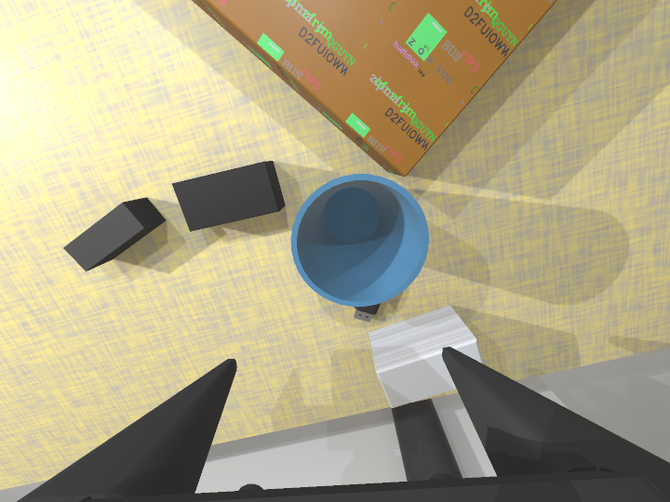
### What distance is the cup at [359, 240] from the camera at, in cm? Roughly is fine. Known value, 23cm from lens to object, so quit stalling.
23cm.

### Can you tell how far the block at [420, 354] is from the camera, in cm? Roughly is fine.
21cm.

